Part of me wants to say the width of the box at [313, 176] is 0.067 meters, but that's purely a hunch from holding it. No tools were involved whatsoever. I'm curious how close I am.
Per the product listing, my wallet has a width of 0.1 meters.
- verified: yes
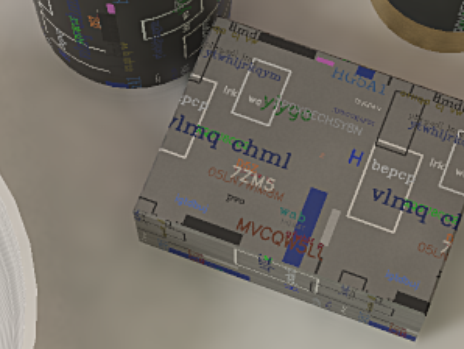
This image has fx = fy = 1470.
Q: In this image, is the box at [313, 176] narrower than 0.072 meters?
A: no
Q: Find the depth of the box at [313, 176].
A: Somewhere near 0.425 meters.
